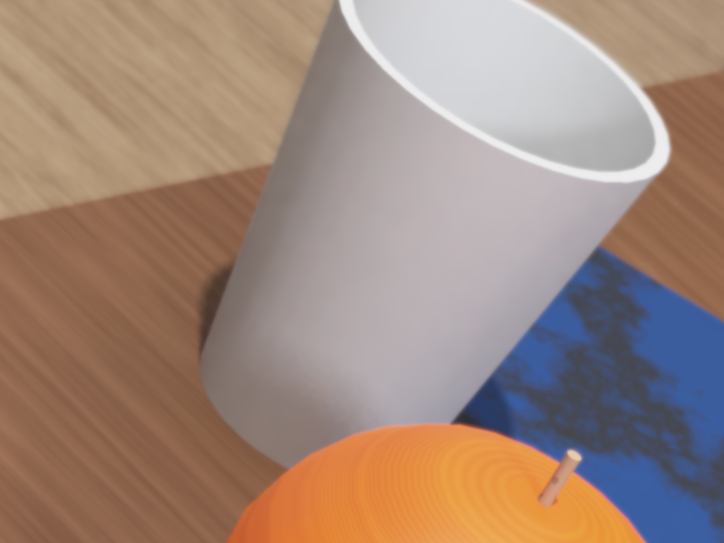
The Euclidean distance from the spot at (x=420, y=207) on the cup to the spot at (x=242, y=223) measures 12.1 cm.
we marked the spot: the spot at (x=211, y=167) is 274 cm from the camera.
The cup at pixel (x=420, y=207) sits 52.3 cm from the camera.
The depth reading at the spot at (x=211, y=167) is 274 cm.
